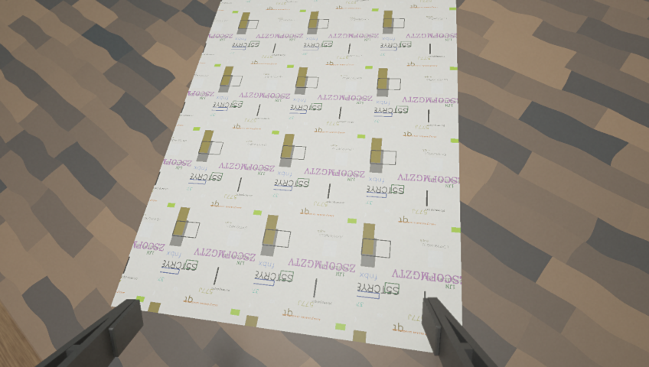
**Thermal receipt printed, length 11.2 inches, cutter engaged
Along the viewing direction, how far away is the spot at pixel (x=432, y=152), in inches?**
9.5

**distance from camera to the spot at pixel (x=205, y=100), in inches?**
11.3

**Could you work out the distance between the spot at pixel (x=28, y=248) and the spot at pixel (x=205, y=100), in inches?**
6.4

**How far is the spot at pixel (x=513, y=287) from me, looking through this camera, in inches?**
7.9

